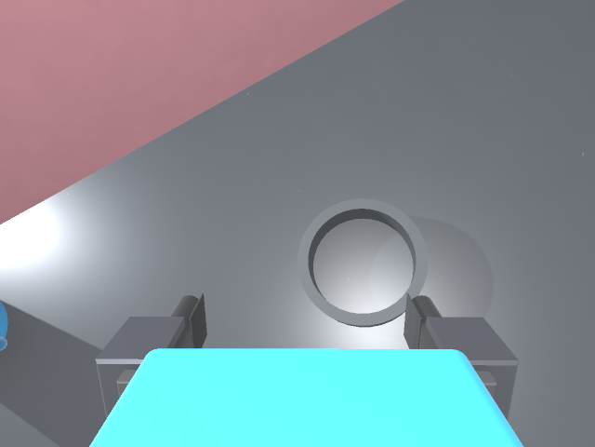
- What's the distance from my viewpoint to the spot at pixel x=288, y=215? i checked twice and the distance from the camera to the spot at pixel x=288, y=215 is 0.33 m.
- 0.33 m
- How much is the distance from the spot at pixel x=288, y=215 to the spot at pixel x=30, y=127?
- 0.592 m
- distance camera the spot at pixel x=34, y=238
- 0.374 m
